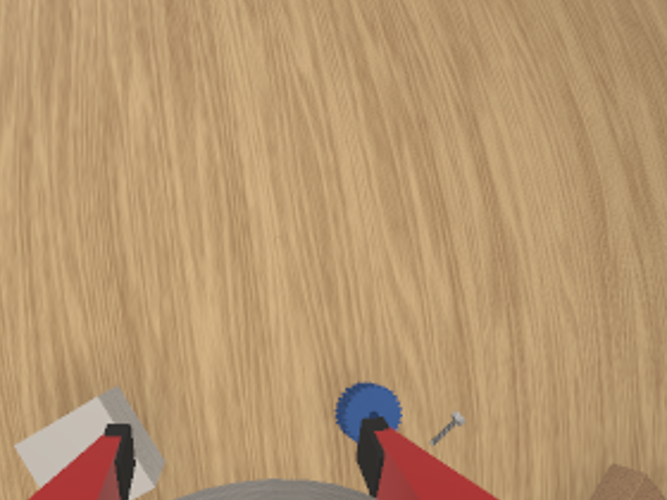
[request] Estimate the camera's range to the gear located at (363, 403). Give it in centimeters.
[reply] 26.7
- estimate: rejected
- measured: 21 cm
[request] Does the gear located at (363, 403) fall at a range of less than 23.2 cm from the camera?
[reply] yep
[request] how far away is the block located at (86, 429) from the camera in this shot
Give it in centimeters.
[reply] 16.1
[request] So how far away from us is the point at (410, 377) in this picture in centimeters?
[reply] 23.4
